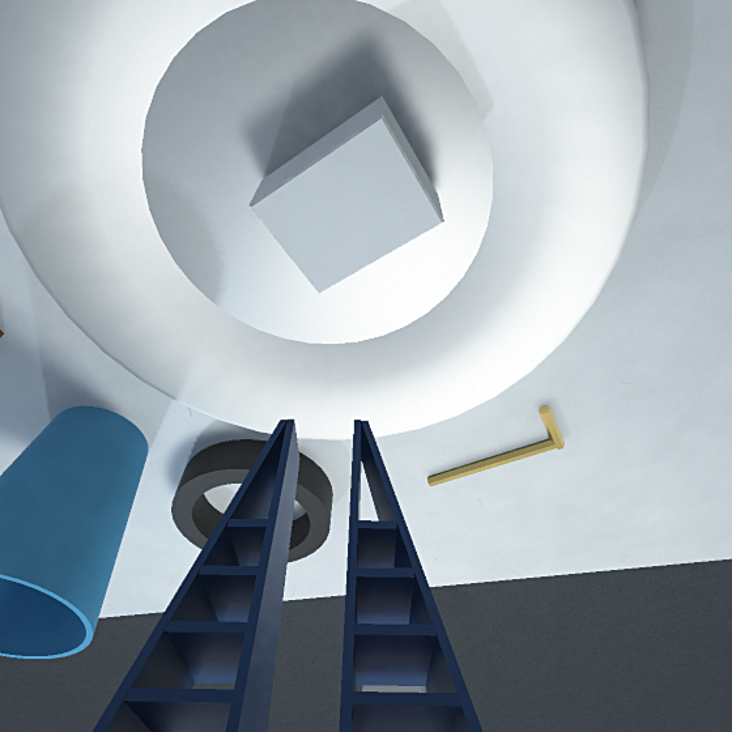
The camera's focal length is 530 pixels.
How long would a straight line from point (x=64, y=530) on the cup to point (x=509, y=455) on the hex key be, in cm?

24.3 cm or so.

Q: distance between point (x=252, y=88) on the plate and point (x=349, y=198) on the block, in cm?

Looks like 5.8 cm.

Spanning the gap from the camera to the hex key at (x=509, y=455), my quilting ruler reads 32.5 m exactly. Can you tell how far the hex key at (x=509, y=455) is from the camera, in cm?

I think there's been a mix-up: it looks like 32.5 cm, not 32.5 m.

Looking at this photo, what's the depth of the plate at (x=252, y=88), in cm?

The camera is 20.2 cm from the plate at (x=252, y=88).

